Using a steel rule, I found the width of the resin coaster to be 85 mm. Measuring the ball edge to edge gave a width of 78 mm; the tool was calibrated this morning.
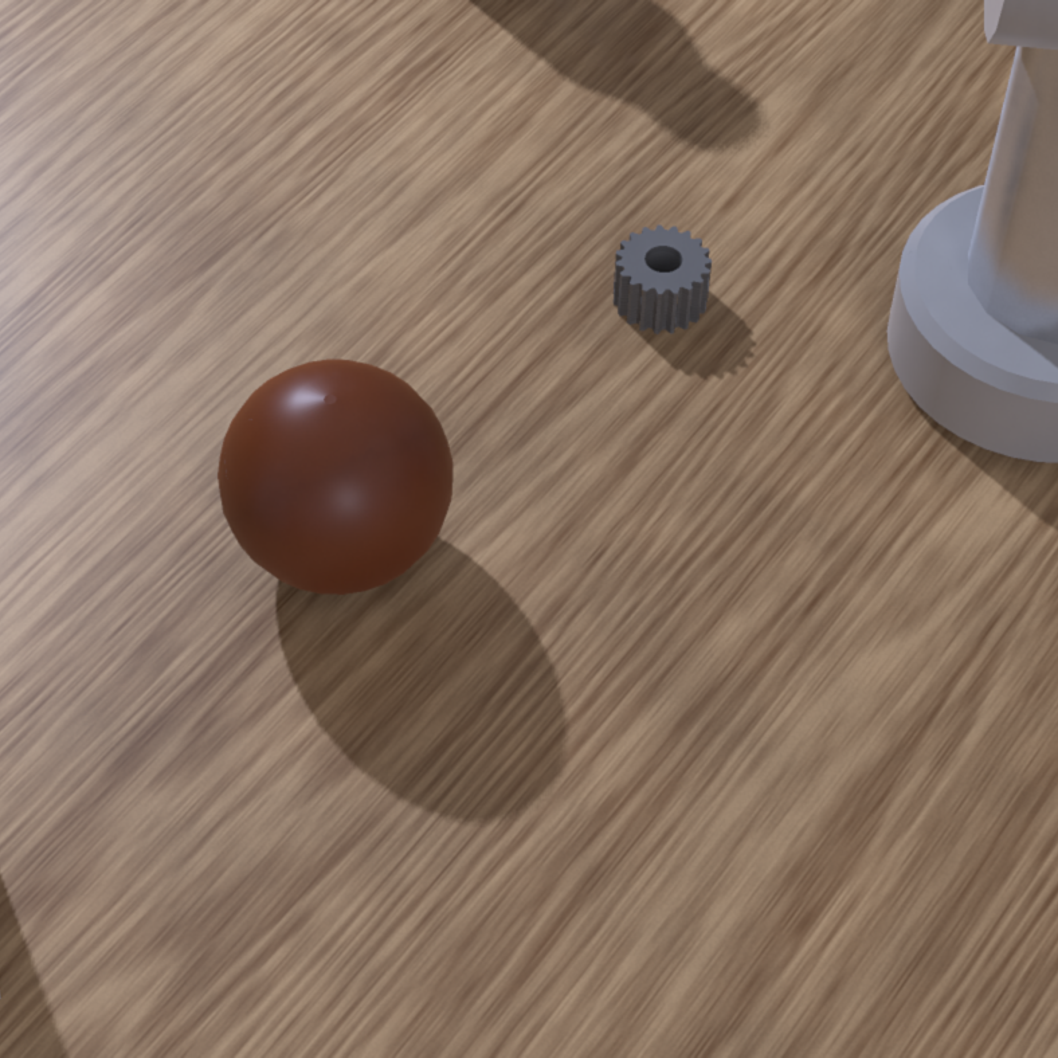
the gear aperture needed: 36 mm
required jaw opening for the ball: 78 mm
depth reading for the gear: 880 mm
